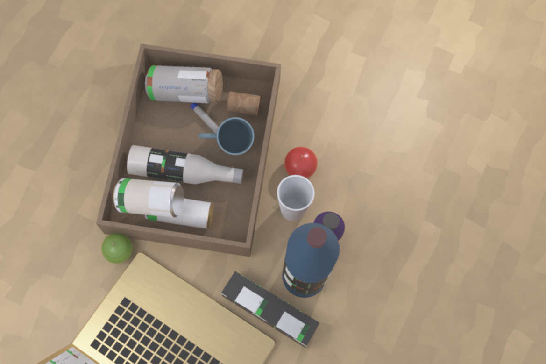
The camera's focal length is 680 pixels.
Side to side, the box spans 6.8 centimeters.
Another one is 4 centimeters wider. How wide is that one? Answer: 10.8 centimeters
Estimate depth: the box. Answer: Roughly 164.1 centimeters
